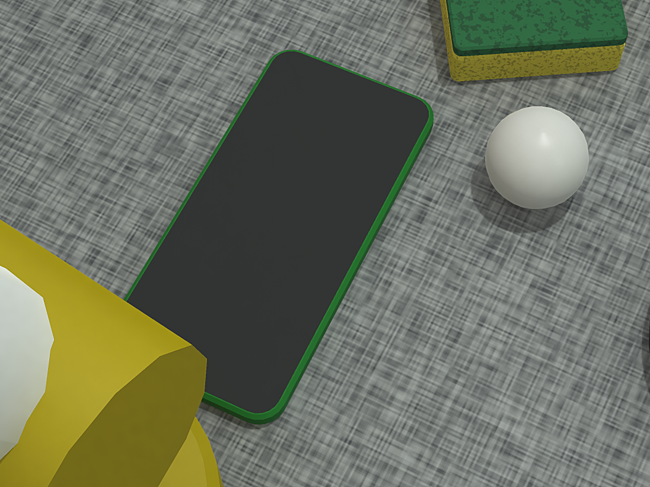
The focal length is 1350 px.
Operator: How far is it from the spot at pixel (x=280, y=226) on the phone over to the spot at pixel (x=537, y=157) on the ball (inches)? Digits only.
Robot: 4
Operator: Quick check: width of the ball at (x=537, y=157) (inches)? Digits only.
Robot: 1.5
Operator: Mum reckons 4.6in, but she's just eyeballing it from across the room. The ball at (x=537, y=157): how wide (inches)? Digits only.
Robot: 1.5
